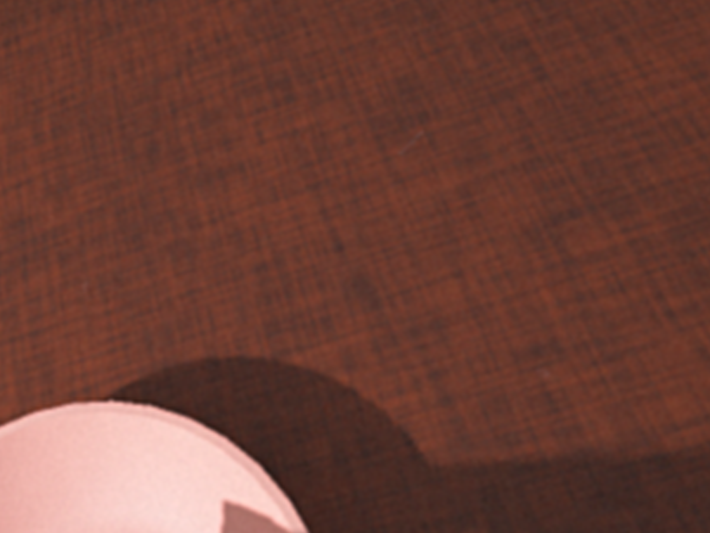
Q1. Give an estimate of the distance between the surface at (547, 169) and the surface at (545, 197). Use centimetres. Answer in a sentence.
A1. Going straight from the surface at (547, 169) to the surface at (545, 197) covers 1.1 cm.

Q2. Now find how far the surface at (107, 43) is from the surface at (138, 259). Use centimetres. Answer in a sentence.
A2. A string stretched from the surface at (138, 259) to the surface at (107, 43) would measure 11.3 cm.

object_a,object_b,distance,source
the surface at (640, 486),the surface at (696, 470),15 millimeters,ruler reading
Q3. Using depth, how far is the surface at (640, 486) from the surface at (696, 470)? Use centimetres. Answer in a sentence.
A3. The vector from the surface at (640, 486) to the surface at (696, 470) has a length of 1.5 cm.

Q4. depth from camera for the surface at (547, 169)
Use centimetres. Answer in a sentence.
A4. The camera is separated from the surface at (547, 169) by 24.4 cm.

